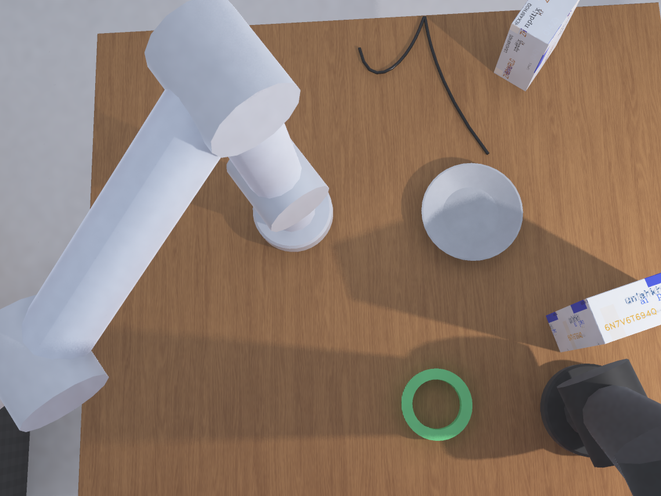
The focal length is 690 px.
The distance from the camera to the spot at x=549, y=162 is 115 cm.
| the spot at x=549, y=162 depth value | 115 cm |
